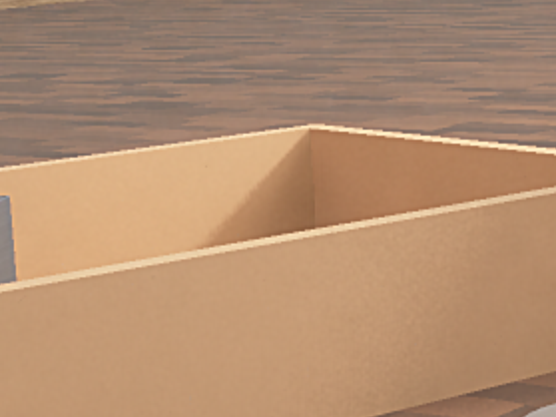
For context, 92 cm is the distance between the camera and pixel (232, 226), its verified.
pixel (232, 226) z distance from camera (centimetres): 92
